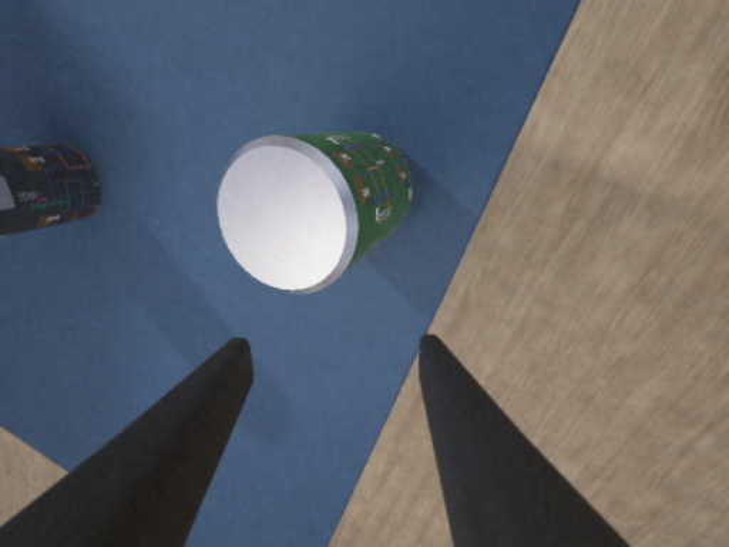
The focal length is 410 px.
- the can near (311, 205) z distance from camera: 0.177 m
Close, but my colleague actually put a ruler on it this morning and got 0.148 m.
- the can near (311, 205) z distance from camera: 0.148 m
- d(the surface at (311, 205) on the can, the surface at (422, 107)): 0.101 m
